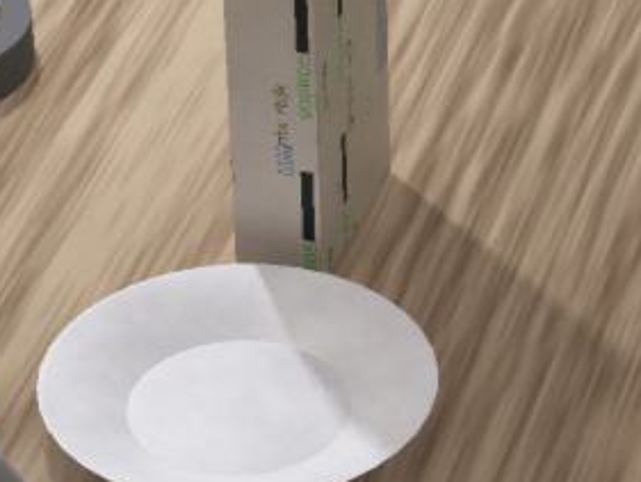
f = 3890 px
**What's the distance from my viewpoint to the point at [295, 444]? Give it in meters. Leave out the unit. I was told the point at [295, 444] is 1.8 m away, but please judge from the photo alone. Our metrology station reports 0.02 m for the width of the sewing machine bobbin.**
1.55

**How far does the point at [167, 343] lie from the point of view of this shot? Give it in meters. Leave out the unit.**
1.6

